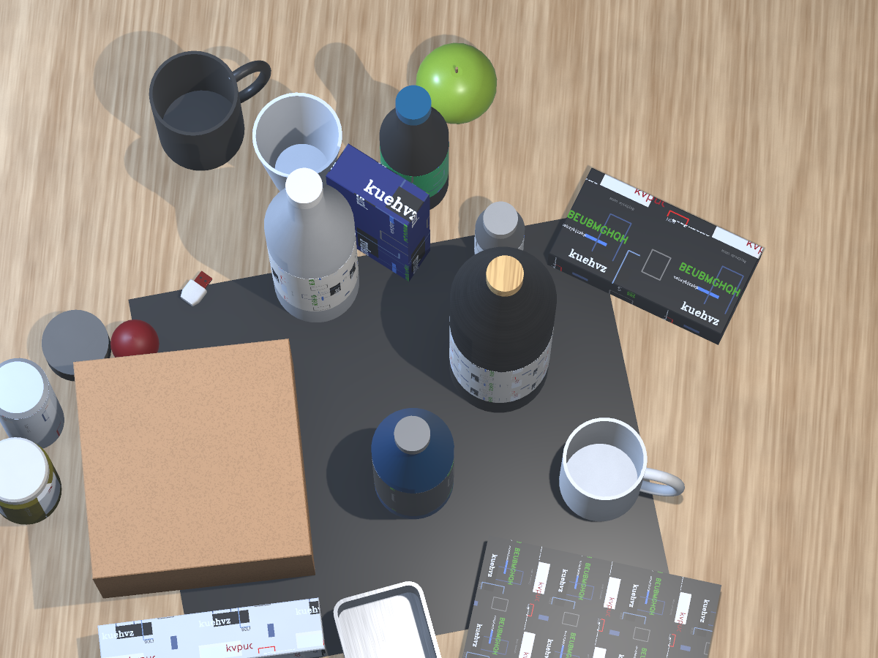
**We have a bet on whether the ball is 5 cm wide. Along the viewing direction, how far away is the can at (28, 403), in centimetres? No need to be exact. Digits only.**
296

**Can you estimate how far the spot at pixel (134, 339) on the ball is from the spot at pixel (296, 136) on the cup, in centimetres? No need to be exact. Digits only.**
24

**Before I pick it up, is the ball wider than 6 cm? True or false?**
False

